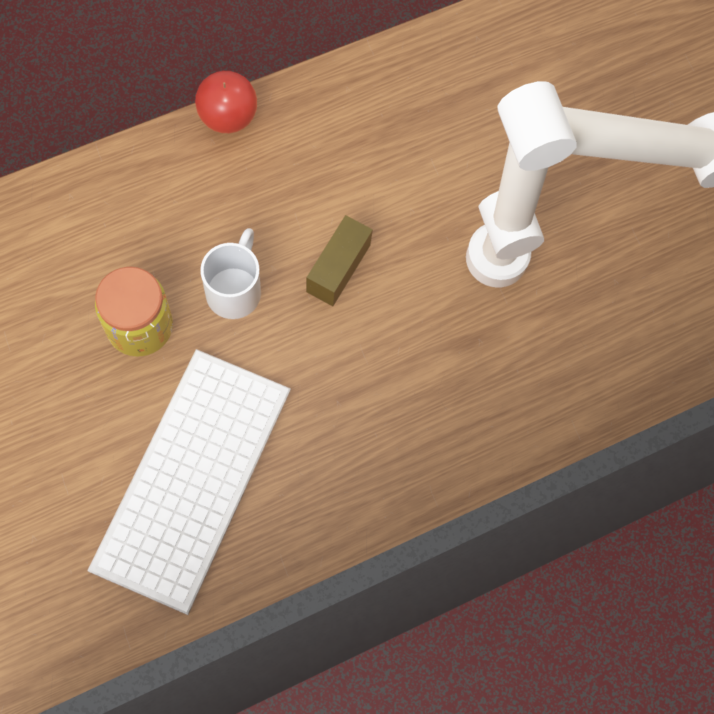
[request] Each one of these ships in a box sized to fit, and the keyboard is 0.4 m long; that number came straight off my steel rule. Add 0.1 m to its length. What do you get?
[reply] 0.5 m
